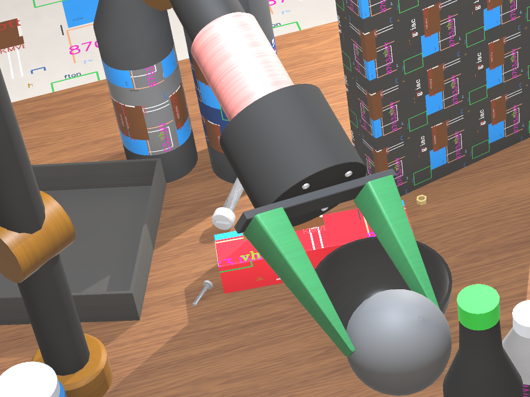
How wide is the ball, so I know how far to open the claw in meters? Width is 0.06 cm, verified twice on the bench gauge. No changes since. 0.06 cm can't be right. It looks like about 0.06 m.
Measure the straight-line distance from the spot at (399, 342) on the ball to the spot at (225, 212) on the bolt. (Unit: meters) Somewhere around 0.613 m.
